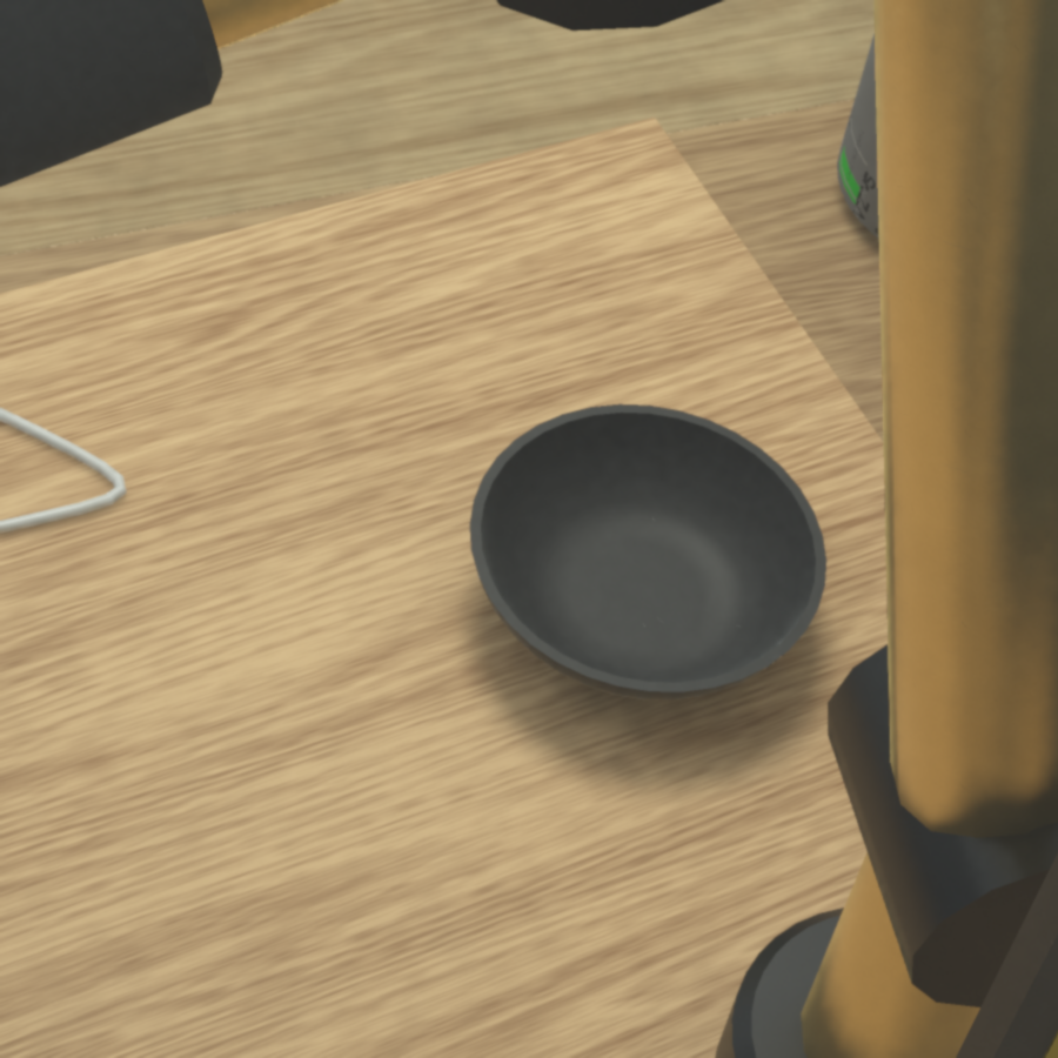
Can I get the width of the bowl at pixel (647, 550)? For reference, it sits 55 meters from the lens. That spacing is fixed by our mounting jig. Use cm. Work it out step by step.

55 meters can't be right, so I'll go by the picture.
Depth ≈ 81.9 cm
Opposite edges: (471, 552), (824, 552)
Span in pixels = 824 - 471 = 353 px
Focal length ≈ 3060 px
Real span = depth × span in pixels / focal length = 81.9 × 353 / 3060 = 9.4 cm
